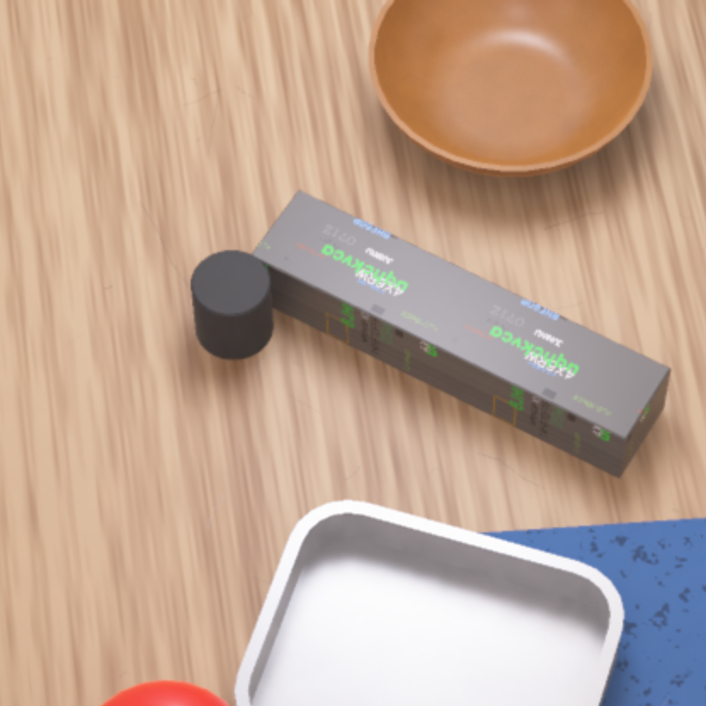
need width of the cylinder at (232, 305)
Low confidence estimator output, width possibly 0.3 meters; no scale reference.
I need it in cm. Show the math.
Depth: about 123.5 cm
Endpoints: (192, 307), (272, 302)
Span in pixels = sqrt((272 - 192)^2 + (307 - 302)^2) = 80 px
Focal length: about 2670 px
True span = depth * span in pixels / focal length = 123.5 * 80 / 2670 = 3.7 cm
